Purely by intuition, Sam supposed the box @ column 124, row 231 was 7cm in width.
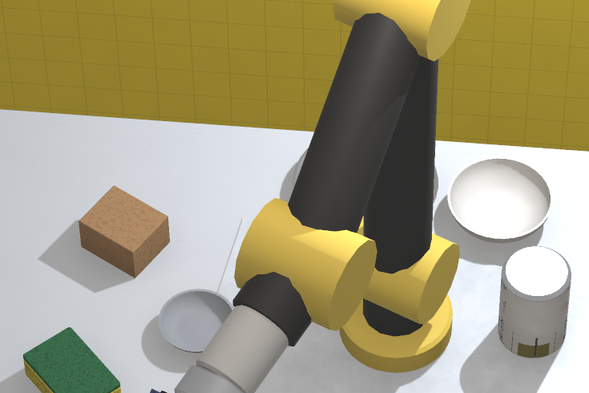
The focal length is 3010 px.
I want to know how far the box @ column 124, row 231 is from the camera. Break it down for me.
Real size: about 9.1 cm
Edge pixels: (89, 210), (159, 252)
Size in the image = sqrt((159 - 89)^2 + (252 - 210)^2) = 82 px
Distance from the camera = focal length * real size / size in the image = 3010 * 9.1 / 82 = 334.0 cm
